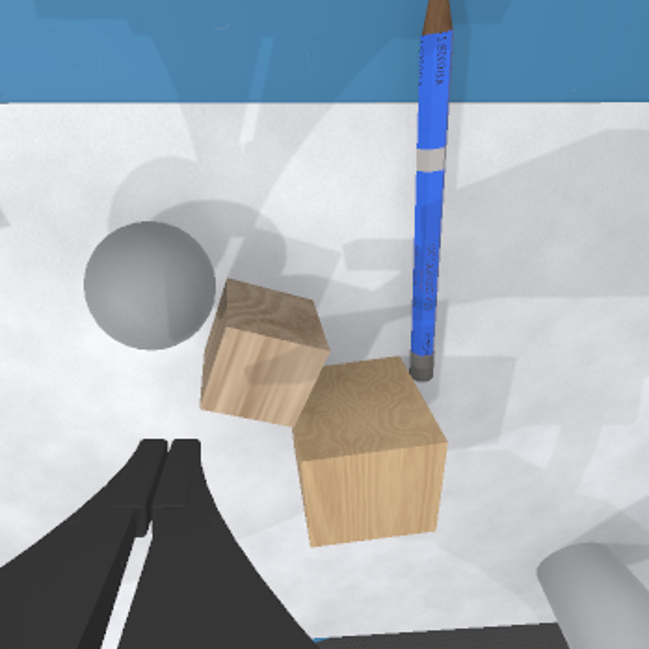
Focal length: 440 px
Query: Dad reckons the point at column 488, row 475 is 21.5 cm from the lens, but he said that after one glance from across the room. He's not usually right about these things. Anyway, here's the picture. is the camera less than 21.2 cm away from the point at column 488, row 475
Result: No
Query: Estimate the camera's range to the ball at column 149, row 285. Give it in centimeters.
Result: 12.2 cm, roughly.
